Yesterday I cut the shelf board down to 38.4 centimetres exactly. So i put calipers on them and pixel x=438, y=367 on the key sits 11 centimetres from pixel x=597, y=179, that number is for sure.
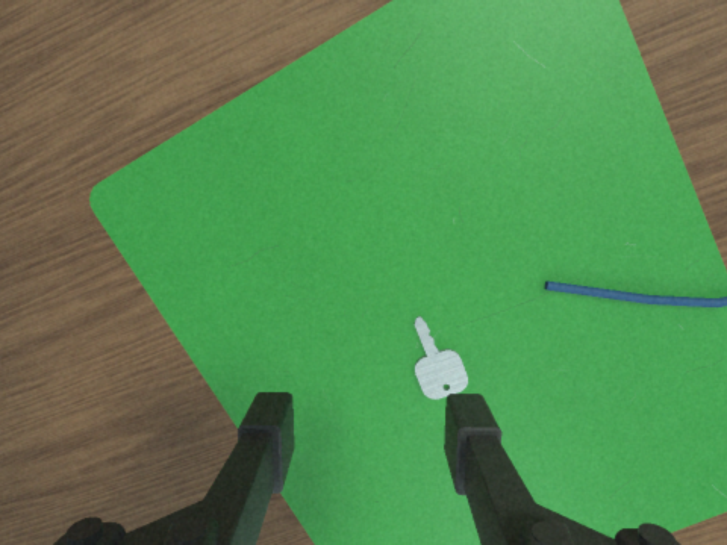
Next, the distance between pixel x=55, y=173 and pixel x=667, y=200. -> roughly 27.5 centimetres
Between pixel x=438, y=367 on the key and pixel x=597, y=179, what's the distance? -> 11 centimetres
